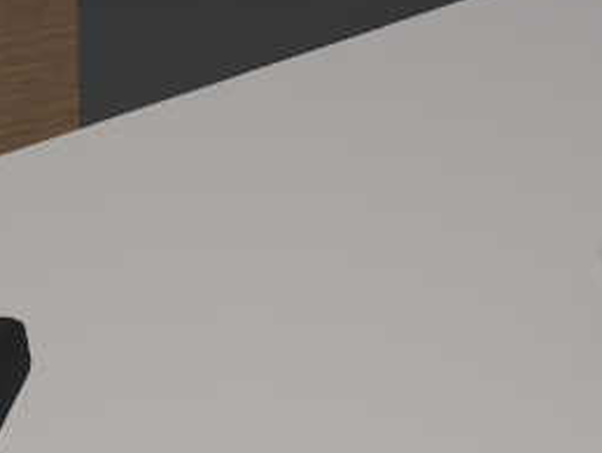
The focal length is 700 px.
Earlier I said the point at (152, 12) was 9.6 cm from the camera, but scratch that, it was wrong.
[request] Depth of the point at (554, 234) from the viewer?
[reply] Estimated at 25.3 cm.
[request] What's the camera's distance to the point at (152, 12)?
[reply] The depth is 31.4 cm.
